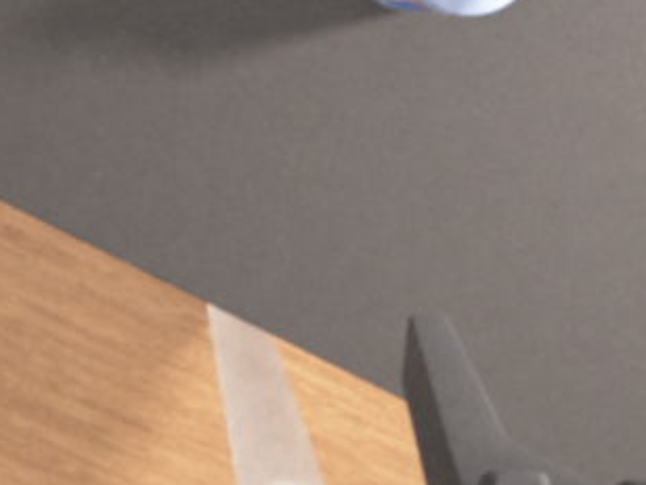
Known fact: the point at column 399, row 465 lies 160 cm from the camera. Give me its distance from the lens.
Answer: 160 cm
